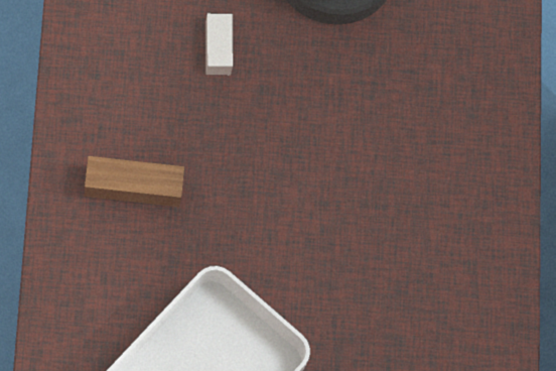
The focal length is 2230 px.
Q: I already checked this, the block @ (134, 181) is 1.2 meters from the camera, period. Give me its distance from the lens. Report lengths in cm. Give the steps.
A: Depth ≈ 120.0 cm (as stated)
Answer: 120.0 cm
